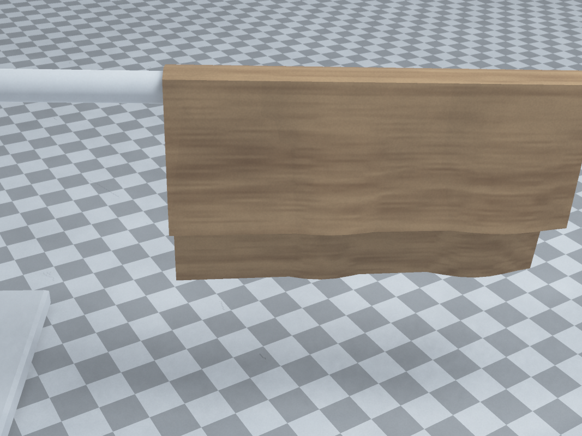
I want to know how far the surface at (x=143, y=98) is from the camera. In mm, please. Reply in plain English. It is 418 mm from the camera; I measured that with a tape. That's 418 mm.
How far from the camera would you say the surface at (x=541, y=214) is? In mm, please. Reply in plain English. The camera is 462 mm from the surface at (x=541, y=214).
